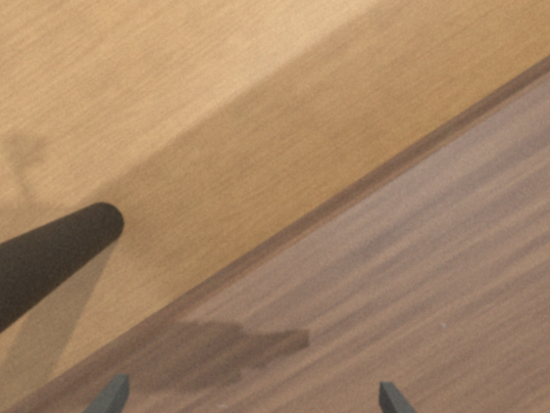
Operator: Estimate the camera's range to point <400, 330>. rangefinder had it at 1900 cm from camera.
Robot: It looks closer to 19.1 cm, so I'd double-check that 1900 cm.
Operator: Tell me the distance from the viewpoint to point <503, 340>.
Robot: 19.6 cm.
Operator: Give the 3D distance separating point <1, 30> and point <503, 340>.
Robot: 95.3 cm.
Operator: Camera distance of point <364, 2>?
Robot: 83.8 cm.
